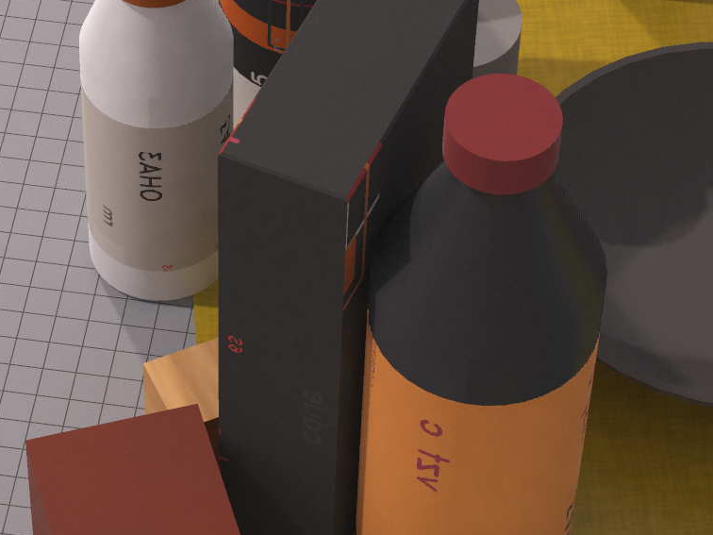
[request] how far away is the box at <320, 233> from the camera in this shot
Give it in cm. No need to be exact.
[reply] 84 cm
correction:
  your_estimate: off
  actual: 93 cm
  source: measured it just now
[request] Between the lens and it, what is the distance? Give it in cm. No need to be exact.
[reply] 93 cm
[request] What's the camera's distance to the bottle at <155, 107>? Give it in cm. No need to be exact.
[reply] 105 cm
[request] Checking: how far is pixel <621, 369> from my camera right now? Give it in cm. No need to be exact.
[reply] 107 cm
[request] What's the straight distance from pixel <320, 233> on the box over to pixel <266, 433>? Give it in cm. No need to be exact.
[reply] 11 cm
